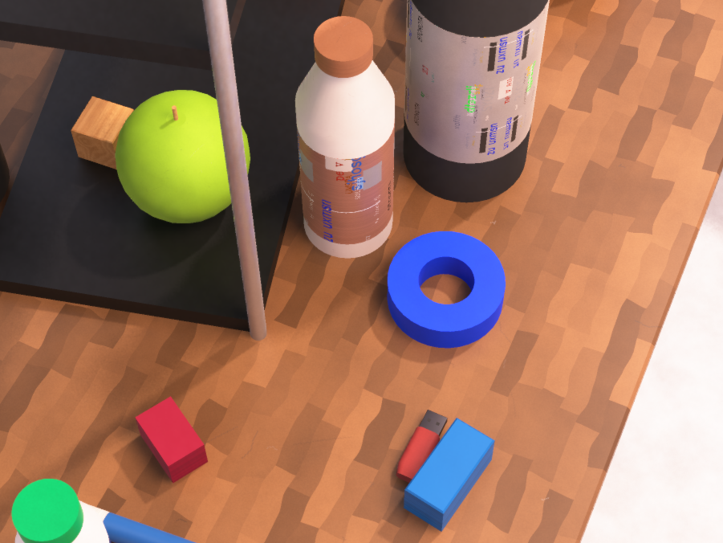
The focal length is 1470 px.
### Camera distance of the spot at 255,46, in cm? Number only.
94

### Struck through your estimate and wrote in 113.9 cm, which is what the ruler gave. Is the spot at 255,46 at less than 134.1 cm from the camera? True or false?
true

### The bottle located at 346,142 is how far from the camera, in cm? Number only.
93.8

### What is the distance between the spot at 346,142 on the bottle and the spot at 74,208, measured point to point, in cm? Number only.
23.4

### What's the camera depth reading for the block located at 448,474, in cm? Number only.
93.1

